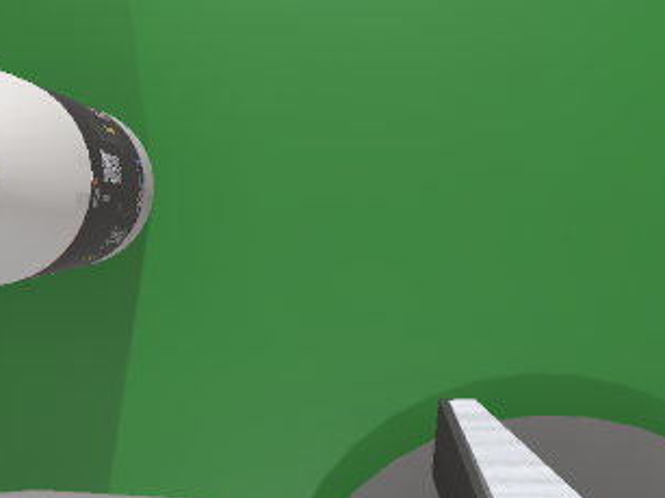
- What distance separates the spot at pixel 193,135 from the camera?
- 293 mm
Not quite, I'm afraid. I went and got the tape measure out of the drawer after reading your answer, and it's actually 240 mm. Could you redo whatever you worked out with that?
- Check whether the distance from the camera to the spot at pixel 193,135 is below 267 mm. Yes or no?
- yes
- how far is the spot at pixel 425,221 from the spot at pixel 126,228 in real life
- 75 mm
